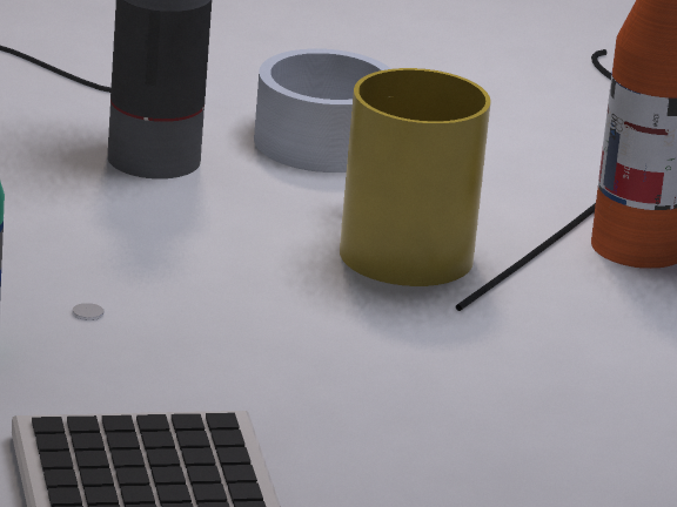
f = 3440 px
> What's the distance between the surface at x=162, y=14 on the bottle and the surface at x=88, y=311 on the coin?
about 0.23 metres
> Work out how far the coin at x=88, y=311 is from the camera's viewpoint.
about 2 metres
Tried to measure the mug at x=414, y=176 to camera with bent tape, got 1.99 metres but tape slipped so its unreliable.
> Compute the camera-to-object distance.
about 2.04 metres
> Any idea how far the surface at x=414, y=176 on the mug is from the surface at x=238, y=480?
about 0.3 metres
